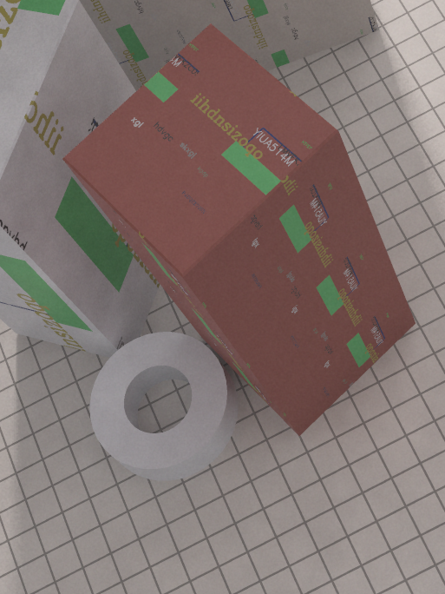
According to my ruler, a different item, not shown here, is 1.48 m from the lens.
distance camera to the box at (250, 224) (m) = 0.48
